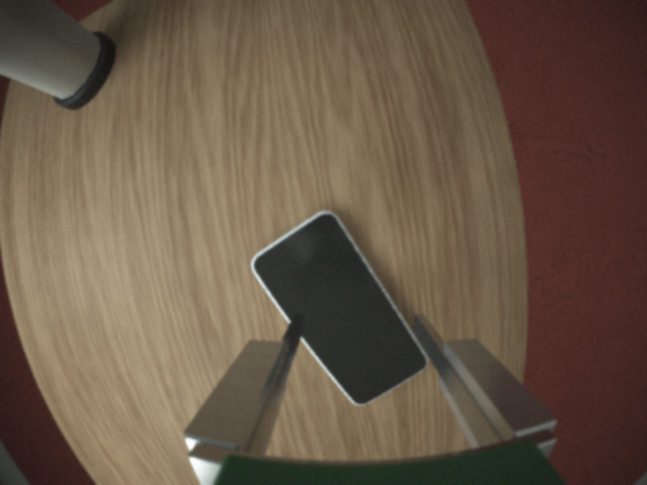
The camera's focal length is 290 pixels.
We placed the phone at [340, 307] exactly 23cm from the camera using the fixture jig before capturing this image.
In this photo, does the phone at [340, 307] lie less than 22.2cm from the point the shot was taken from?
No
